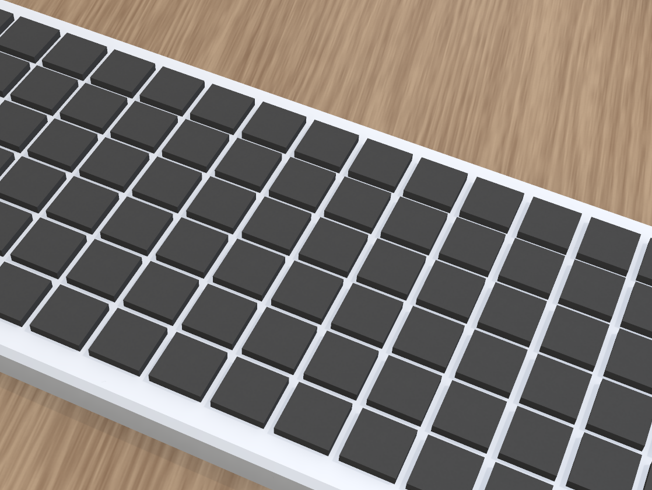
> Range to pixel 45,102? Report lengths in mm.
Roughly 379 millimeters from the viewpoint.
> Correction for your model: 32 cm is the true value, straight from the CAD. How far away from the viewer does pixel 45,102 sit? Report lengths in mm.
Using the given value, 320 millimeters.
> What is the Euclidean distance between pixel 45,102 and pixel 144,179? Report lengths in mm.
41 millimeters
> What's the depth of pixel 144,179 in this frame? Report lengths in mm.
The camera is 304 millimeters from pixel 144,179.
